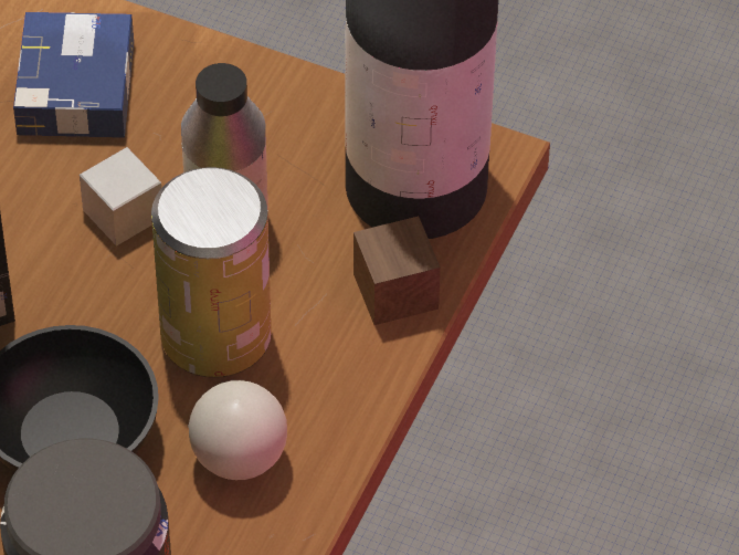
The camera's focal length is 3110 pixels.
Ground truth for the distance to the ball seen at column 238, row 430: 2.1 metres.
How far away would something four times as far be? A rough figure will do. 8.4 metres
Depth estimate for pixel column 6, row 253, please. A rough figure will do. 2.2 metres
